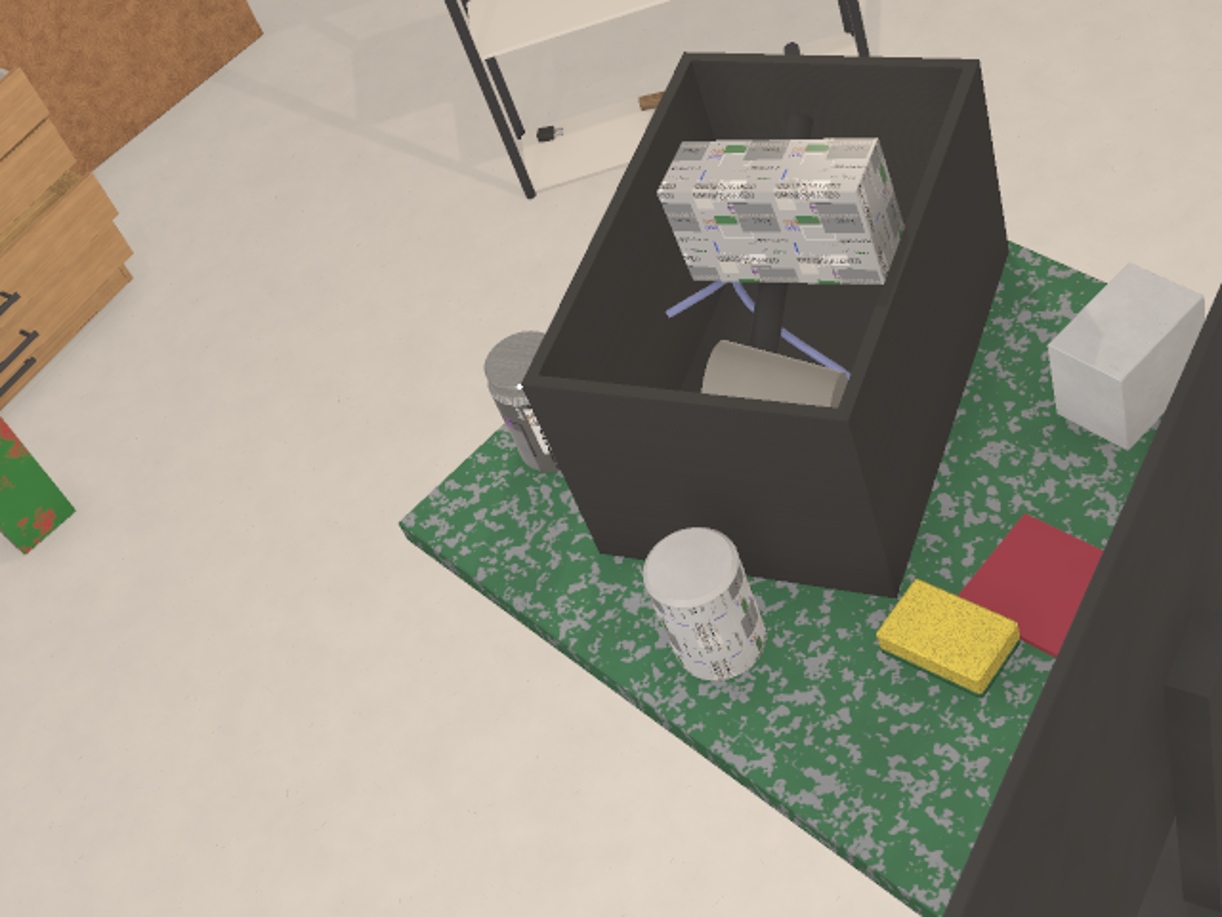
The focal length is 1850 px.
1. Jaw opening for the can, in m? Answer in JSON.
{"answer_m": 0.07}
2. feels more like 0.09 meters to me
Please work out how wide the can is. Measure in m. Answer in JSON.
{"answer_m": 0.07}
